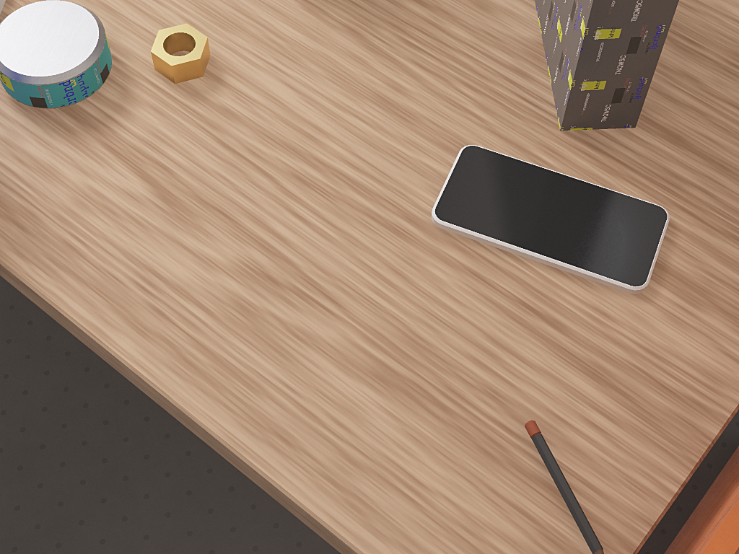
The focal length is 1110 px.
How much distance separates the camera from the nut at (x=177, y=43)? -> Around 85.8 cm
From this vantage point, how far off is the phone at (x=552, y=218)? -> Around 77.7 cm
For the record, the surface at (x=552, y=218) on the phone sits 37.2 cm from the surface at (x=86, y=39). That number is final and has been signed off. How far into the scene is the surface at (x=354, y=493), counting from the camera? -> Around 68.7 cm
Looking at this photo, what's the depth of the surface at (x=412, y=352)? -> Around 73.9 cm
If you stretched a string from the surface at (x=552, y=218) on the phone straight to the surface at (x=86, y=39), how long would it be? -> 37.2 cm
